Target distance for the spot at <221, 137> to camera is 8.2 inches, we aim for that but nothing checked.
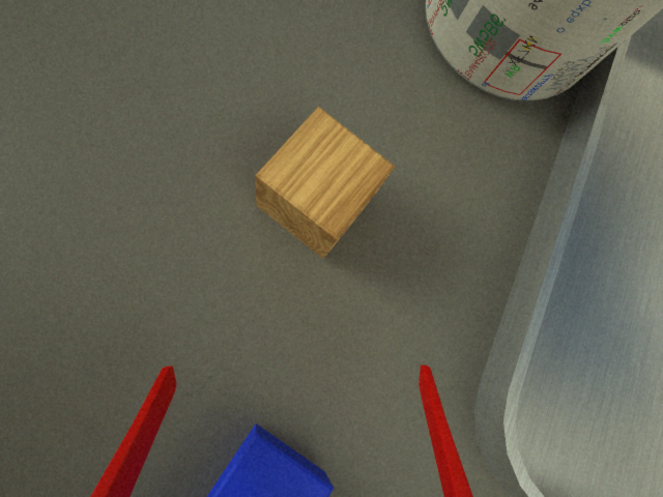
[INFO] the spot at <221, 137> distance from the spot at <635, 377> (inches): 6.7
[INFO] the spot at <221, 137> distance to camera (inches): 6.3
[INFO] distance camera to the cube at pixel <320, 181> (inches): 5.2
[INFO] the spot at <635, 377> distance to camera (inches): 6.3
